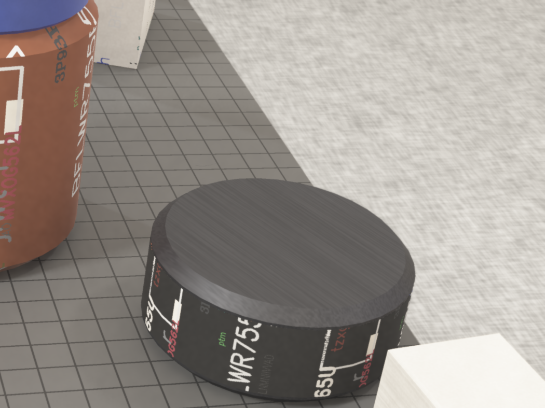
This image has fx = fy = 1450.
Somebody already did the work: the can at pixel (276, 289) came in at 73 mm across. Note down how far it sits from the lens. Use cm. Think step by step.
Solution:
Actual span ~ 7.3 cm (as stated)
Edge pixels: (145, 270), (407, 310)
Apparent span = sqrt((407 - 145)**2 + (310 - 270)**2) = 265 px
Depth = focal length * actual span / apparent span = 1450 * 7.3 / 265 = 39.9 cm
